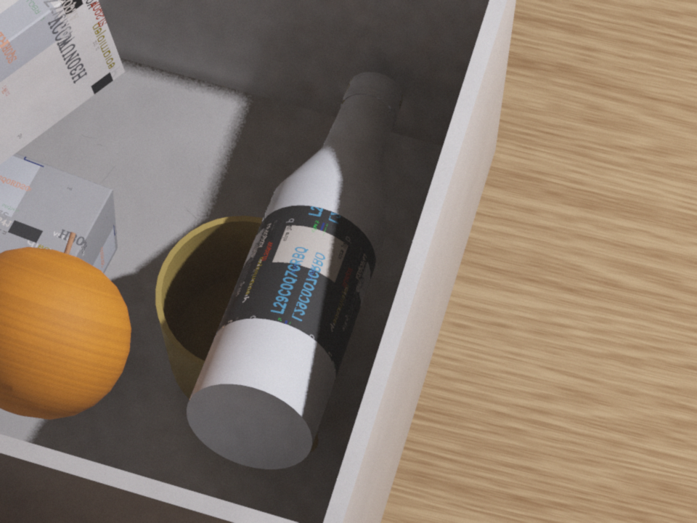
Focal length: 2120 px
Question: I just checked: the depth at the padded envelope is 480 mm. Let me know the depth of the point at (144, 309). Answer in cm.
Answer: 115.4 cm

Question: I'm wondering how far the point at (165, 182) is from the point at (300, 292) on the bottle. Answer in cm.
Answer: 22.2 cm

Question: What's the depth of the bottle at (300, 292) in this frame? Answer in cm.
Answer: 98.3 cm

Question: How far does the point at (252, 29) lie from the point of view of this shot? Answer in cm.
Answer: 112.8 cm

